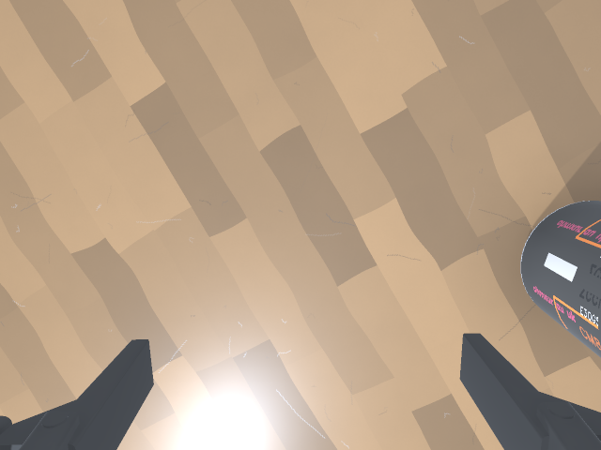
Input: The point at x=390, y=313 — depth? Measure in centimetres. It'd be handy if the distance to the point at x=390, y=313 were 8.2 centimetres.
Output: 24.3 centimetres.
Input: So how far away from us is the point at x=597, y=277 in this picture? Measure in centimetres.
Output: 16.2 centimetres.
